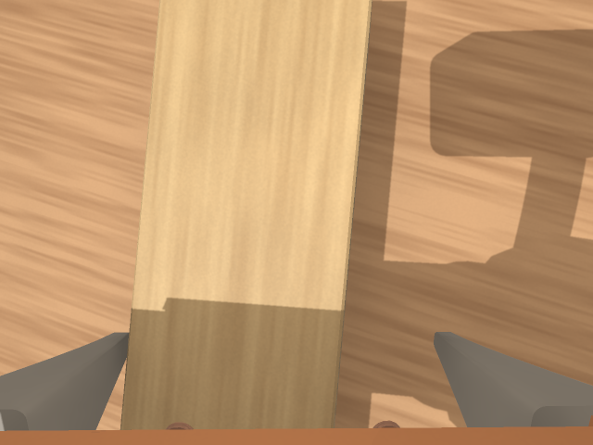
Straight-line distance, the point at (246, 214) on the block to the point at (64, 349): 10.1 centimetres.
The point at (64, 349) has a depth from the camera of 15.7 centimetres.
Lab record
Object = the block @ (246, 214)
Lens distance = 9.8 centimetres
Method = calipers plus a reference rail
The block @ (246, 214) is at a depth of 9.8 centimetres.
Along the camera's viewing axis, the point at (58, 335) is 14.3 centimetres out.
